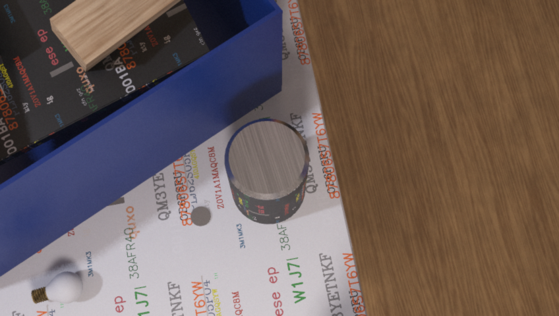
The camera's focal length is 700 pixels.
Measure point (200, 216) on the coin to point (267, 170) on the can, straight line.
Straight line: 0.129 meters.
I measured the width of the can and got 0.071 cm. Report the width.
0.071 cm can't be right. It looks like about 0.071 meters.
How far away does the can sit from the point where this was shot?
About 0.601 meters.
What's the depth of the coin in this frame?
The coin sits about 0.699 meters away.
